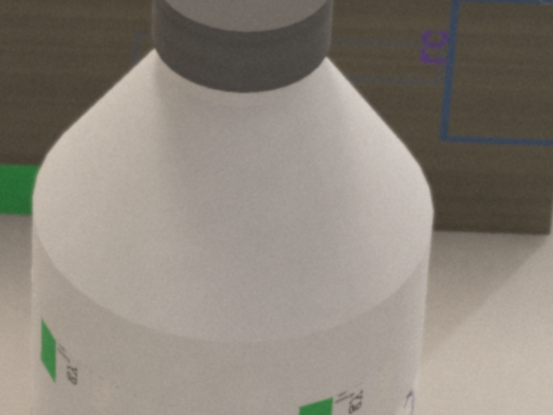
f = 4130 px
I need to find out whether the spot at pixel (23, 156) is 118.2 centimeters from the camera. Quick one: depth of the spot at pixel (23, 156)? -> 87.4 centimeters
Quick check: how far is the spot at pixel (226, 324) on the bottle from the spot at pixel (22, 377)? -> 16.6 centimeters
